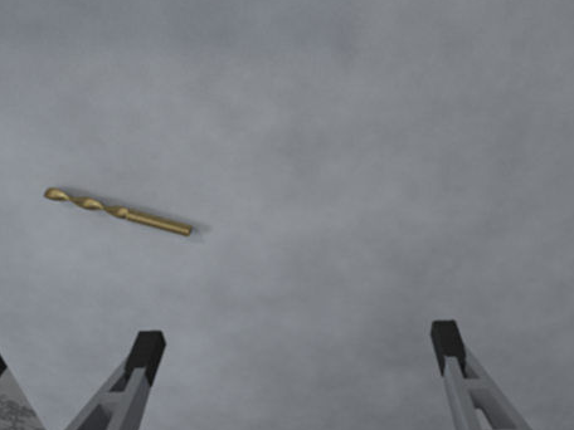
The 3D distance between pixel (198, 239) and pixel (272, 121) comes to 8.5cm.
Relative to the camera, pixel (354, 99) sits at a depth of 23cm.
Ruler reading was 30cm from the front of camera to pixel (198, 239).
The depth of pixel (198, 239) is 30cm.
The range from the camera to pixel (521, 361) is 33.3cm.
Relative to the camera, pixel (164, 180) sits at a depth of 28.2cm.
